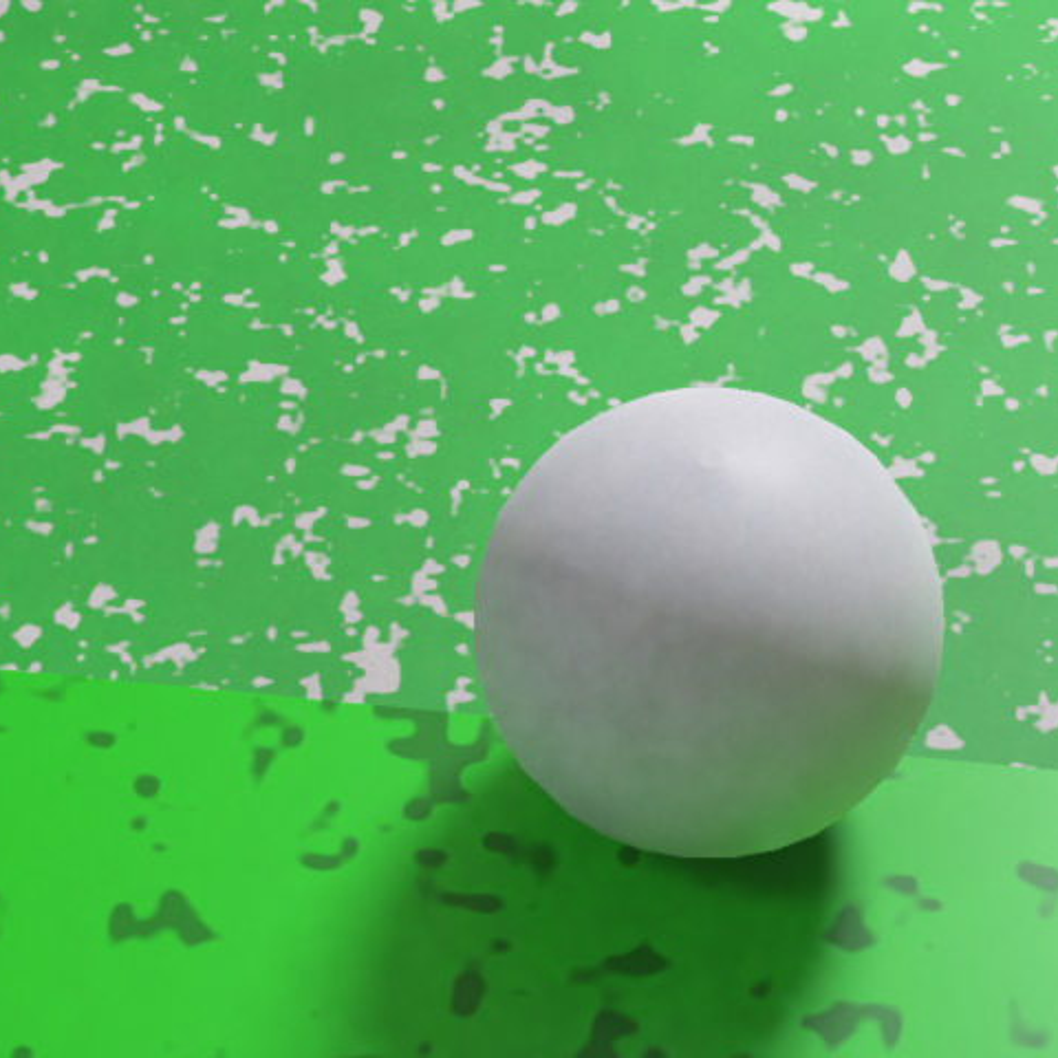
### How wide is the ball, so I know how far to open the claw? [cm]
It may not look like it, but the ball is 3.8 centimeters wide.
That's given as 3.8 centimeters.

